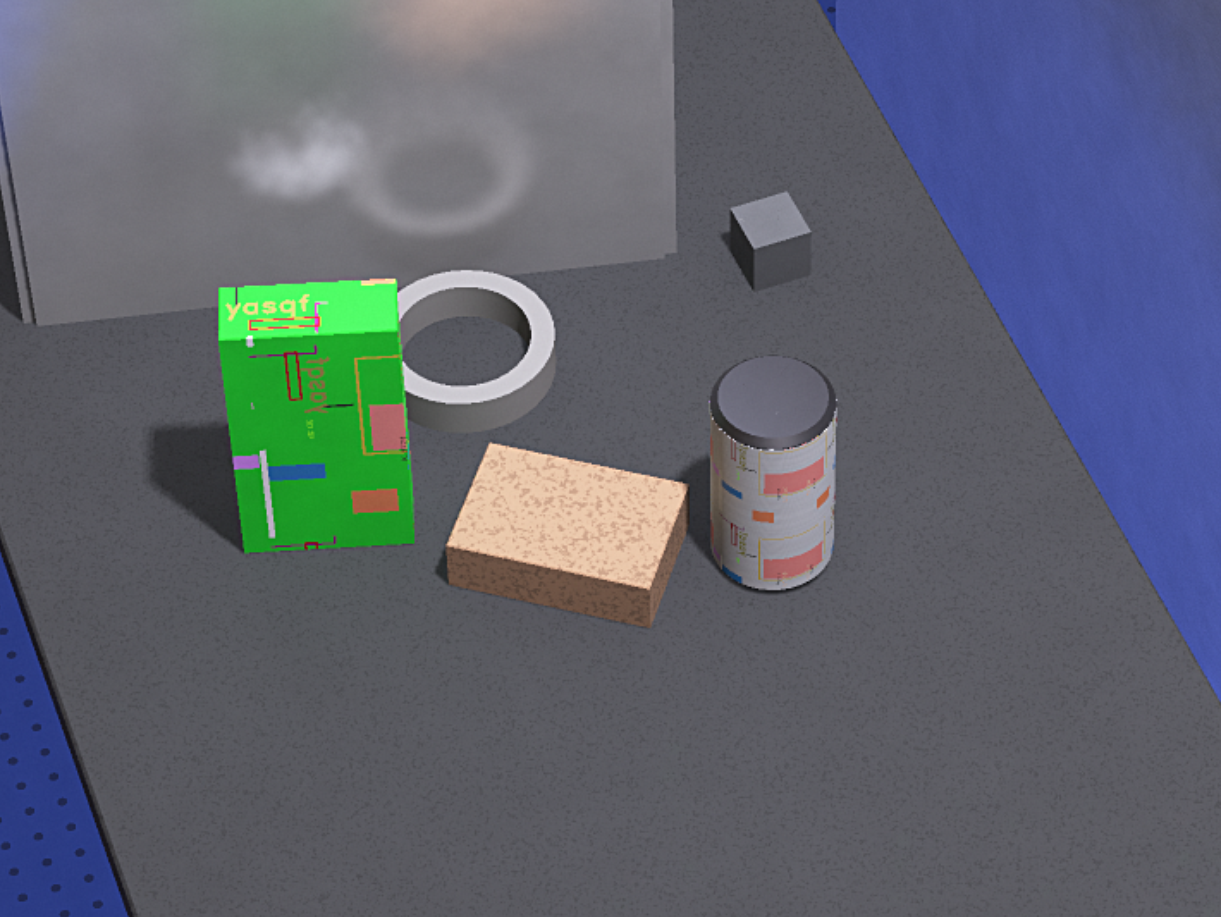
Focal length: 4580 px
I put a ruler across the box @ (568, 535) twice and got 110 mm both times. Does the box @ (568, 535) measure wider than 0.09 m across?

Yes

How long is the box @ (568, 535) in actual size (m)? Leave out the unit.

0.16

